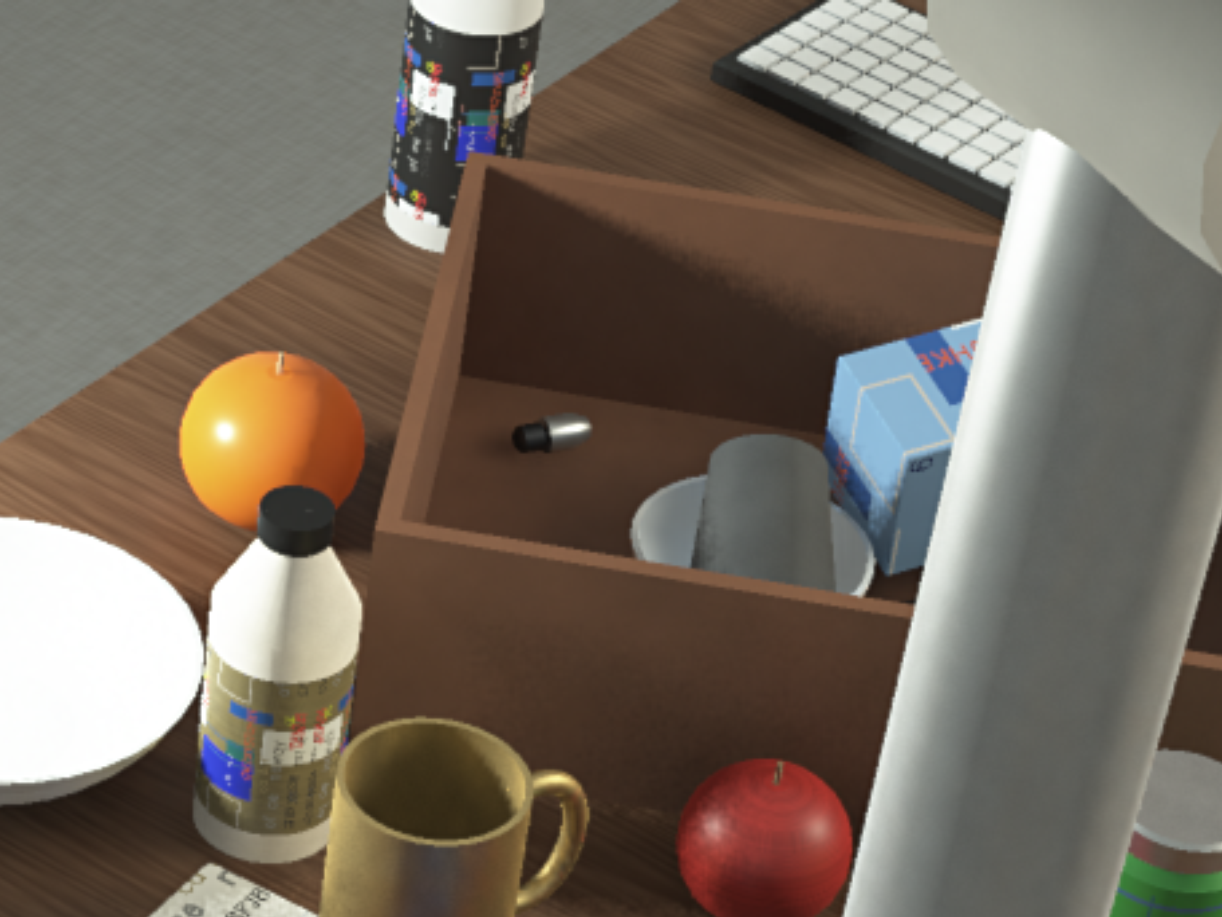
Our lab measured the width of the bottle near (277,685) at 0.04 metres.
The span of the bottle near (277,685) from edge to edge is 0.04 metres.
